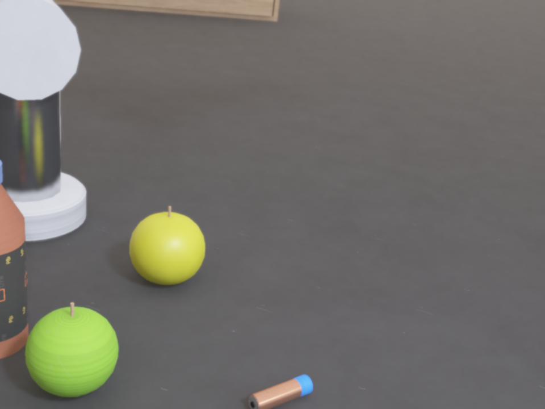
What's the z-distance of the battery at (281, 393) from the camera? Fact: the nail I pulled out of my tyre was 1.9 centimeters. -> 51.2 centimeters.
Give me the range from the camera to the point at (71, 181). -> 76.8 centimeters.
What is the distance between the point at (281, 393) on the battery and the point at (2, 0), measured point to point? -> 41.2 centimeters.
